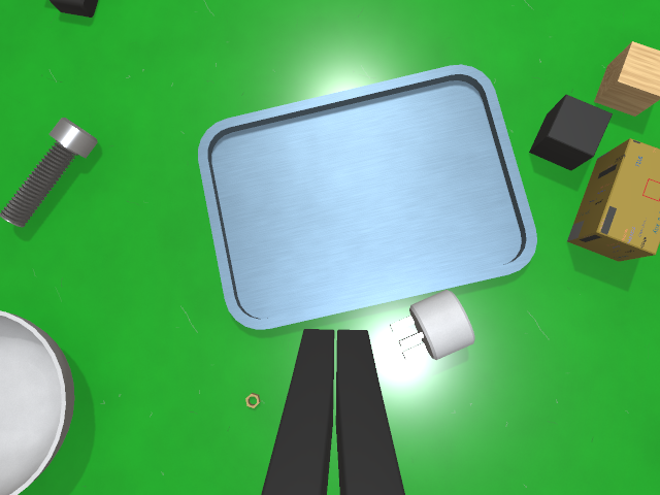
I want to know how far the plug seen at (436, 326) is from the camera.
318 millimetres.

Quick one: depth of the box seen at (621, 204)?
317 millimetres.

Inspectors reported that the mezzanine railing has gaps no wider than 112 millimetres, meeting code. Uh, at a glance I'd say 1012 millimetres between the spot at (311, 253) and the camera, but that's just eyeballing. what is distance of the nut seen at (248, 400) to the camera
352 millimetres.

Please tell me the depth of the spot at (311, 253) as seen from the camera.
366 millimetres.

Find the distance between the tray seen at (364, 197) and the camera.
370 millimetres.

